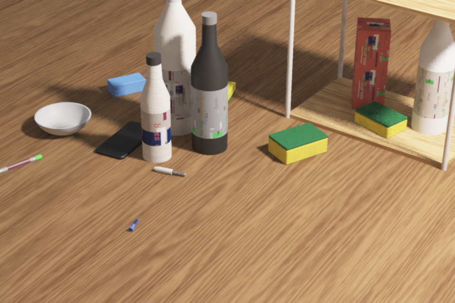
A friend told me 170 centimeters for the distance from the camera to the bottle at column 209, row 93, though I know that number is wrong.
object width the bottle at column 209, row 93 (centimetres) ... 7
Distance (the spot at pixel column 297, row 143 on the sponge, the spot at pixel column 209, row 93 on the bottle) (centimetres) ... 21
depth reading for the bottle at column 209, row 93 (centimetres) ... 193
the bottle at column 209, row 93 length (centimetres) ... 31
